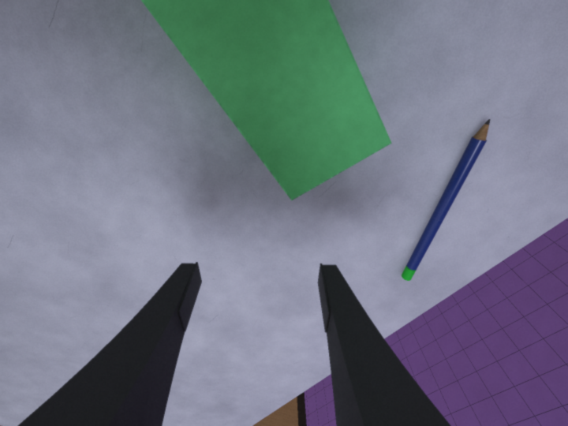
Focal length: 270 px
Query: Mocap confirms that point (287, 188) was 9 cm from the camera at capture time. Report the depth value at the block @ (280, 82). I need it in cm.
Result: 7.2 cm.
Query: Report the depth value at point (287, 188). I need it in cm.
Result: 9 cm.
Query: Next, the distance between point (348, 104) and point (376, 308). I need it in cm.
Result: 17.1 cm.
